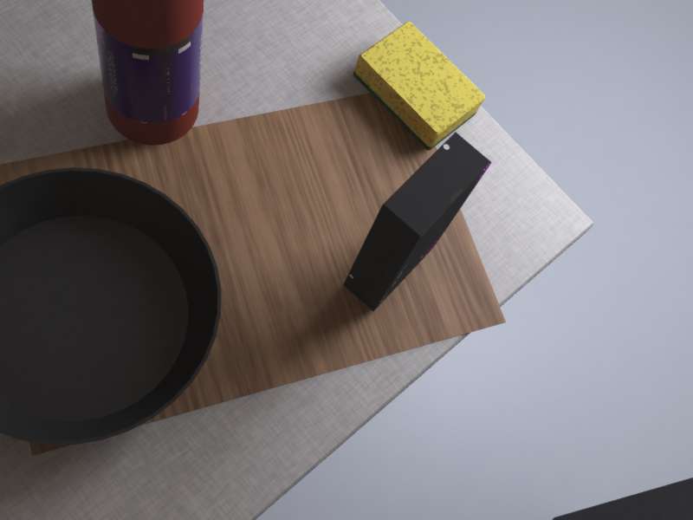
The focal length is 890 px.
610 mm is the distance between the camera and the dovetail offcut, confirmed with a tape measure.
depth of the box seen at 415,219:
667 mm
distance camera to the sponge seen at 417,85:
882 mm
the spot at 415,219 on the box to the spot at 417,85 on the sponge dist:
259 mm
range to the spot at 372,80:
890 mm
